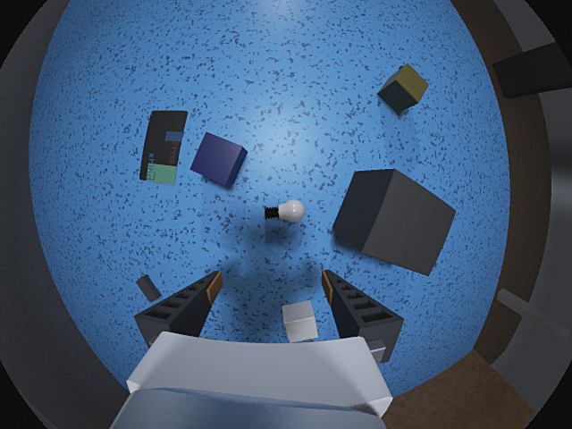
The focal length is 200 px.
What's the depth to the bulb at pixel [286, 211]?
Roughly 0.191 m

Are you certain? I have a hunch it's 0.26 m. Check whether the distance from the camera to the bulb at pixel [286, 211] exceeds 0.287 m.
No

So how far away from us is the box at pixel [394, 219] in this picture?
Roughly 0.135 m

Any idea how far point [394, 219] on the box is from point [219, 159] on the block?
Roughly 0.151 m

